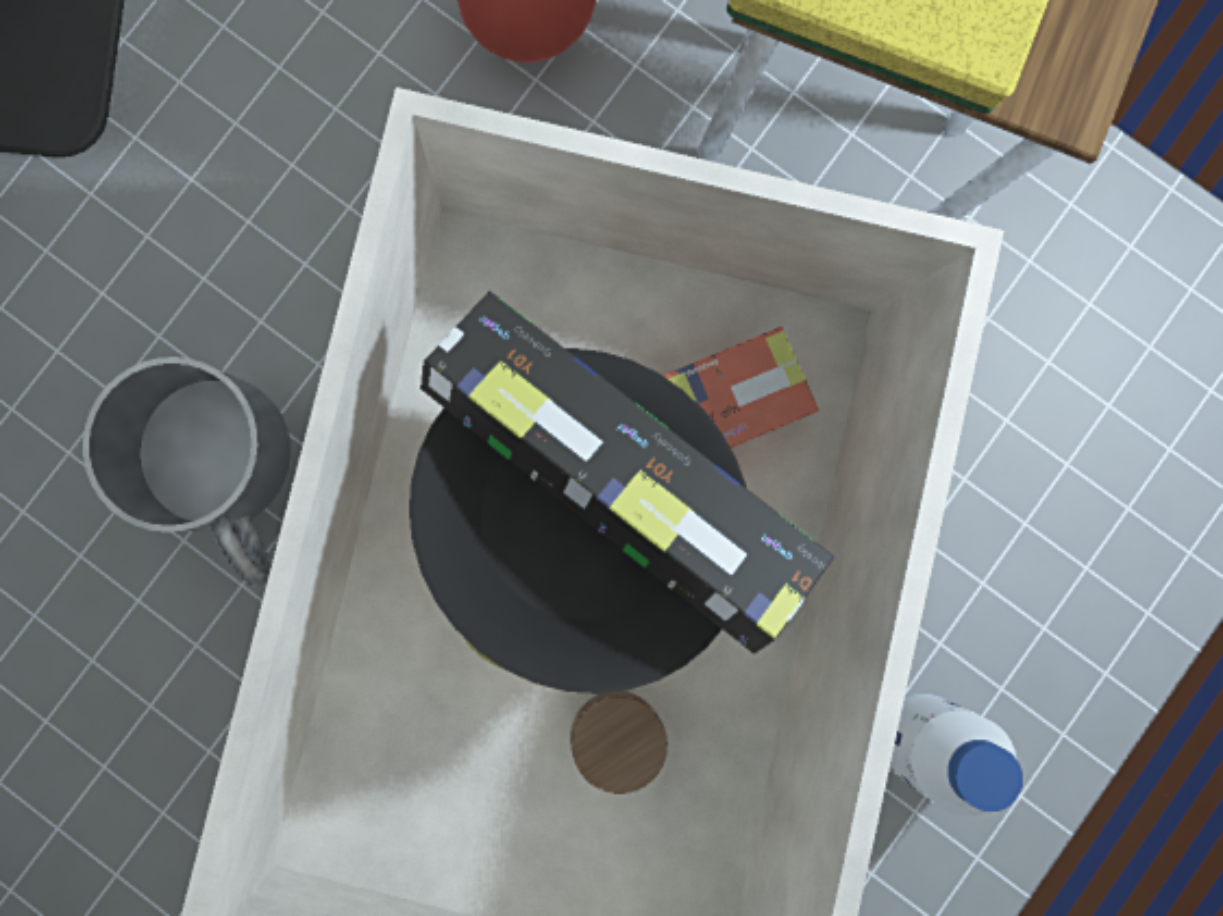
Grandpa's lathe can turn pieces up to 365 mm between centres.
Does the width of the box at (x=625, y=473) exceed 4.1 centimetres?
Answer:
Yes
